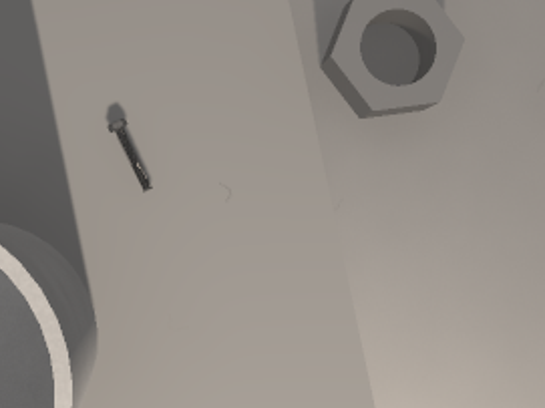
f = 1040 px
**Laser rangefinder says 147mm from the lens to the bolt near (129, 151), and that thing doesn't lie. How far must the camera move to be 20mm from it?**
That comes to 127mm.

